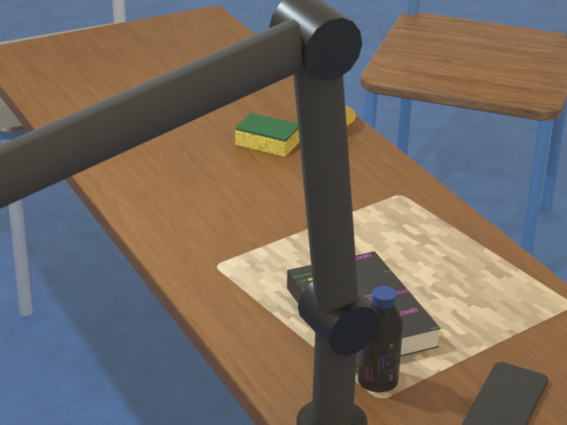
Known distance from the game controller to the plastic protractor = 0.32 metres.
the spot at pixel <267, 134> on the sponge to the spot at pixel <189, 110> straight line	0.986 metres
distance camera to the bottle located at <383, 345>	1.627 metres
